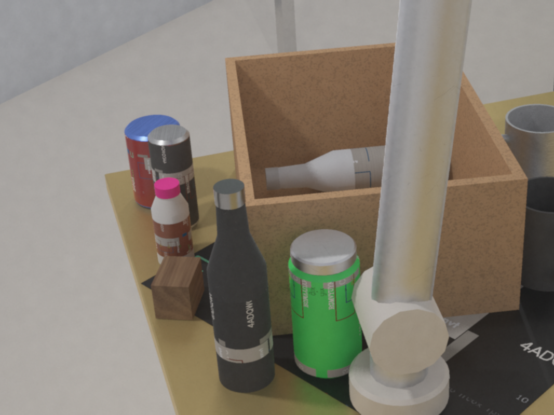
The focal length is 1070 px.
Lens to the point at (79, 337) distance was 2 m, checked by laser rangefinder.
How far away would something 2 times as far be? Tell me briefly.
It works out to 4 m.
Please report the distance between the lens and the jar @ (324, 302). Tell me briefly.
It's 0.796 m away.
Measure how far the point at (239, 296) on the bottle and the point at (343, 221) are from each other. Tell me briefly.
0.111 m
